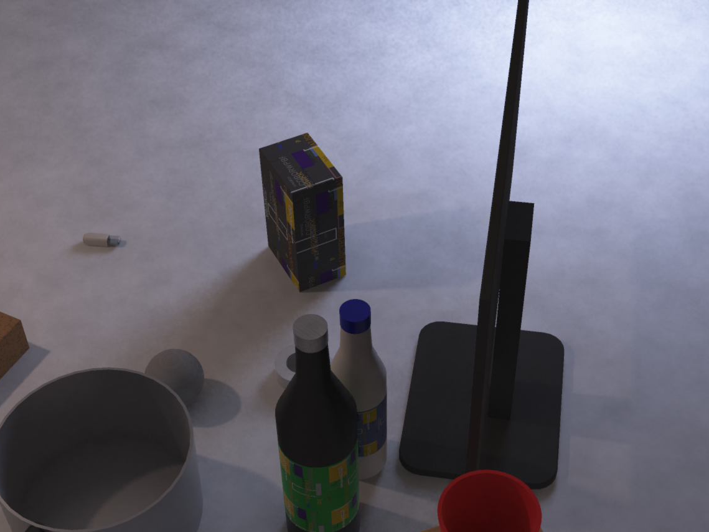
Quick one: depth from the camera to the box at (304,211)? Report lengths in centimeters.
138.9 cm
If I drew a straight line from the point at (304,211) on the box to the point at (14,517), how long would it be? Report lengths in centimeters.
47.8 cm
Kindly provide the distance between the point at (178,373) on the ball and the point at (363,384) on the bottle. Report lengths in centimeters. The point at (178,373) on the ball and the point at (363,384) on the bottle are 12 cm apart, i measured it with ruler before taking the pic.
12 cm
